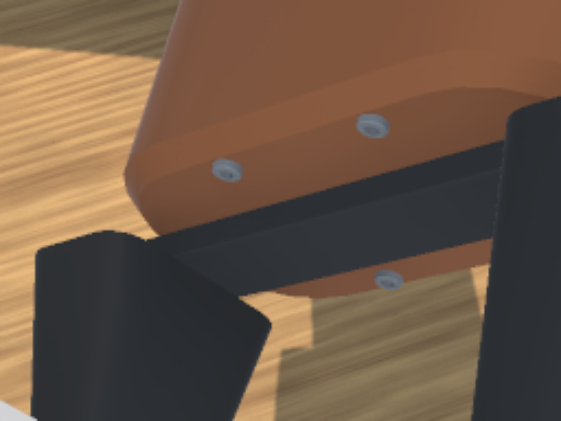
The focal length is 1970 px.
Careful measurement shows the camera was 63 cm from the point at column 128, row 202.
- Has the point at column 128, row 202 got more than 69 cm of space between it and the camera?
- No
